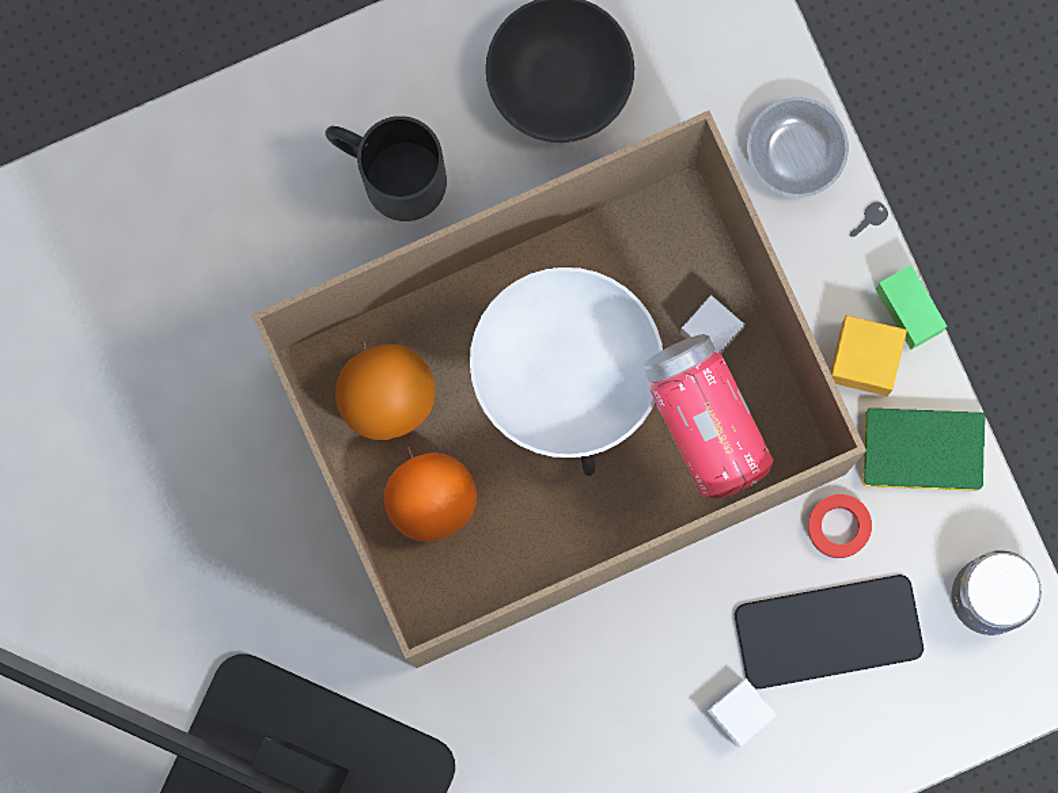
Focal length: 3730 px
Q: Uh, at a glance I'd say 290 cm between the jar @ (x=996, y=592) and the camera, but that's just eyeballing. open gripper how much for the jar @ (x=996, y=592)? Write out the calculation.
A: Depth ~ 308.0 cm
Edge pixels: (956, 613), (1035, 573)
Size in the image = sqrt((1035 - 956)**2 + (613 - 573)**2) = 89 px
Physical size = depth * size in the image / focal length = 308.0 * 89 / 3730 = 7.3 cm
